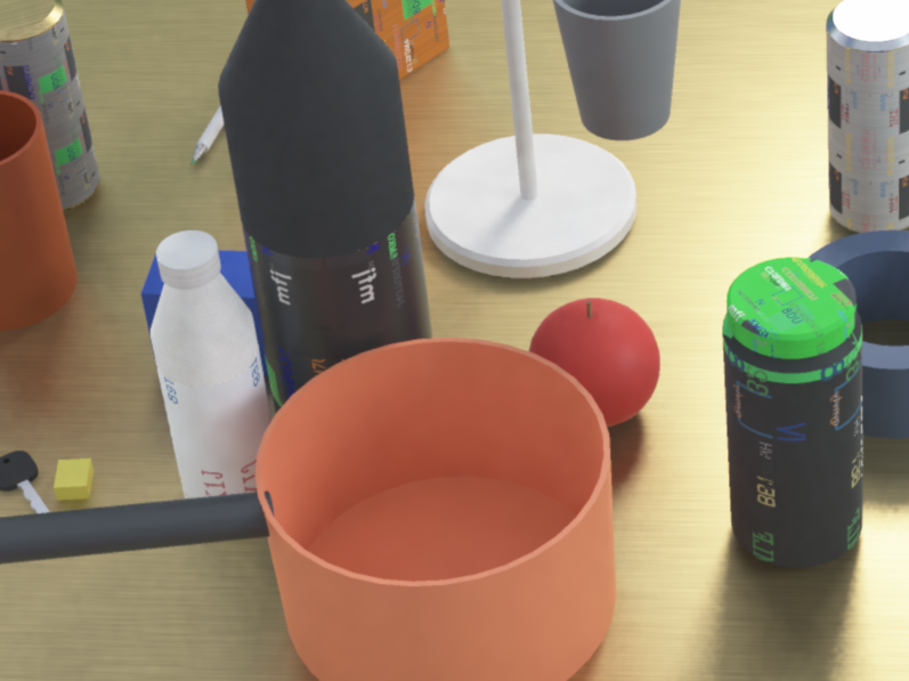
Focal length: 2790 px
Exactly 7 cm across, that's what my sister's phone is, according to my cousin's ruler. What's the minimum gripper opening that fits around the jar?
6 cm
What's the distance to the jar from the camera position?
130 cm
